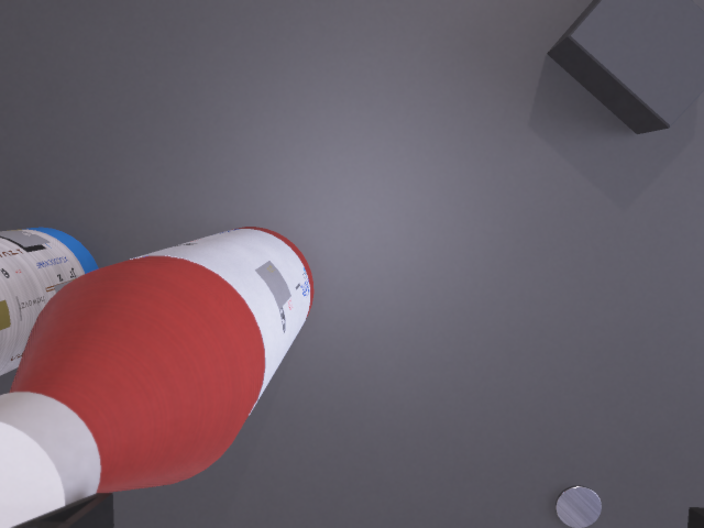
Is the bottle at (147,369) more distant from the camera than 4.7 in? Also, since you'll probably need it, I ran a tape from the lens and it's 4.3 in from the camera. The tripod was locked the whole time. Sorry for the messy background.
Nope.
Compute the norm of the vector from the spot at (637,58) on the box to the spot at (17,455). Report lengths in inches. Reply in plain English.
As the crow flies, the spot at (637,58) on the box to the spot at (17,455) is 8.4 in.
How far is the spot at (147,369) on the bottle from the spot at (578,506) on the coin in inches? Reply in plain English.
In the real scene, the spot at (147,369) on the bottle and the spot at (578,506) on the coin are separated by 8.5 in, point to point.
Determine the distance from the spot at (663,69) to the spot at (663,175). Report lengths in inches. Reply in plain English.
The segment joining the spot at (663,69) and the spot at (663,175) has a length of 1.9 in.
